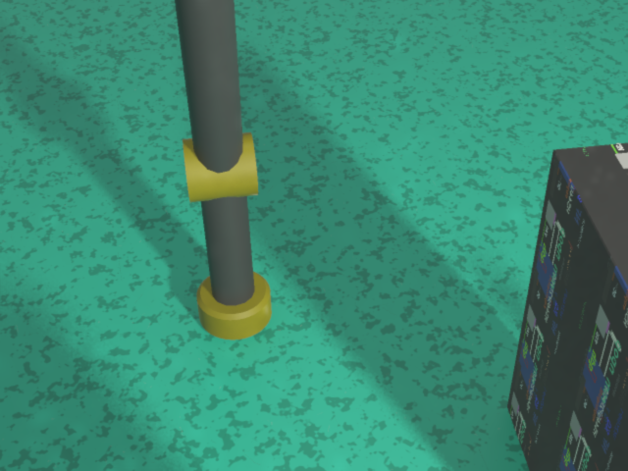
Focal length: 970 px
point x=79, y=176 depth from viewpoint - 1121 mm
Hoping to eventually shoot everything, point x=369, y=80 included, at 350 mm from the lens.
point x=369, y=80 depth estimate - 1264 mm
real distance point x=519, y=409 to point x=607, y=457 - 194 mm
